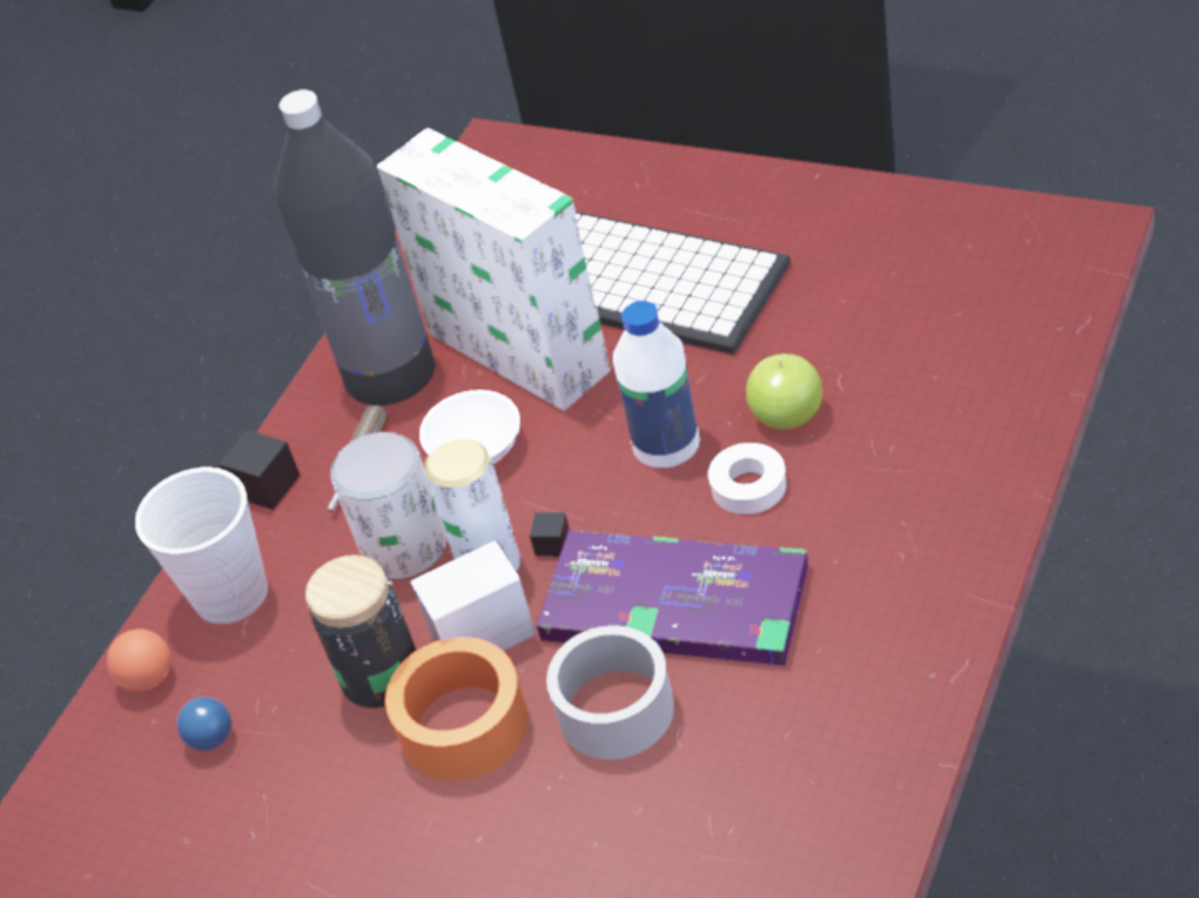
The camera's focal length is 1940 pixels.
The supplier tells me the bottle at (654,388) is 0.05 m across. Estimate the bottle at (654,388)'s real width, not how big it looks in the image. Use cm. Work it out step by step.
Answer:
Physical size ≈ 5.0 cm (given)
Answer: 5.0 cm
